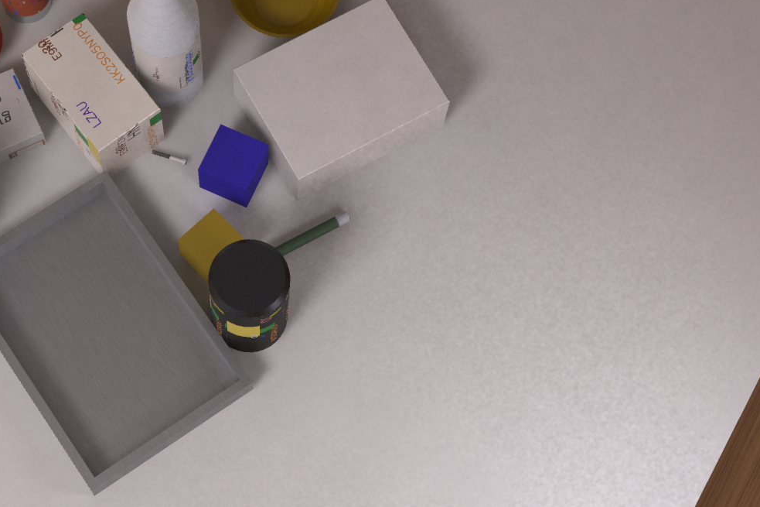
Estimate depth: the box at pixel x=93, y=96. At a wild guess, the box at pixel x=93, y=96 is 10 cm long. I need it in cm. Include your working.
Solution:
Actual span ≈ 13.3 cm
Opposite edges: (47, 36), (141, 155)
Apparent span = √((141 - 47)² + (155 - 36)²) = 152 px
Focal length ≈ 1670 px
Depth = focal length × actual span / apparent span = 1670 × 13.3 / 152 = 146.1 cm
